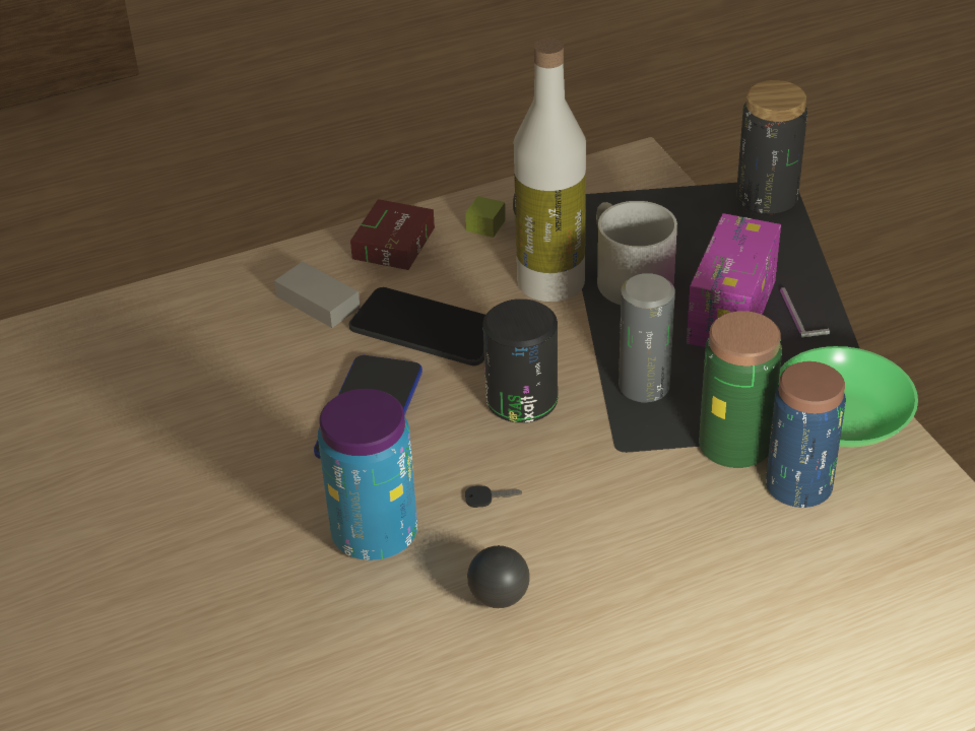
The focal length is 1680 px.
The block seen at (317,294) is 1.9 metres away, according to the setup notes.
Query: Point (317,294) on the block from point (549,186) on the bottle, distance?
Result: 0.3 metres
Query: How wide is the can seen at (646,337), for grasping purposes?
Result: 0.05 metres
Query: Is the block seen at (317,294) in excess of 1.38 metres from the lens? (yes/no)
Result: yes
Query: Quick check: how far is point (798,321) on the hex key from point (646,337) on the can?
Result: 0.24 metres
